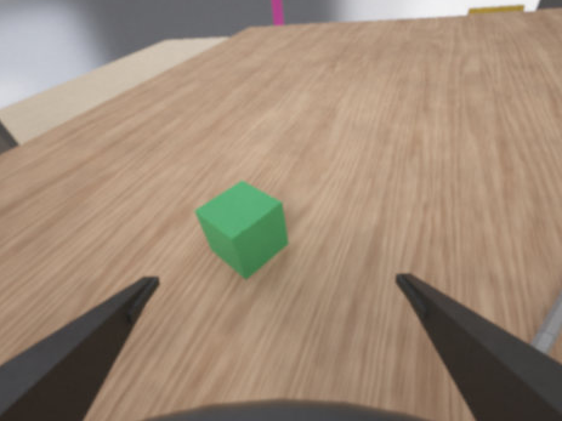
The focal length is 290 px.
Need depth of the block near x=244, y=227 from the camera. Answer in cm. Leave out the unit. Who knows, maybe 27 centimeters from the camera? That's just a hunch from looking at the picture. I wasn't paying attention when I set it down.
20.3
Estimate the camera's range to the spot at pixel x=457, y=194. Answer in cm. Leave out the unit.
27.3
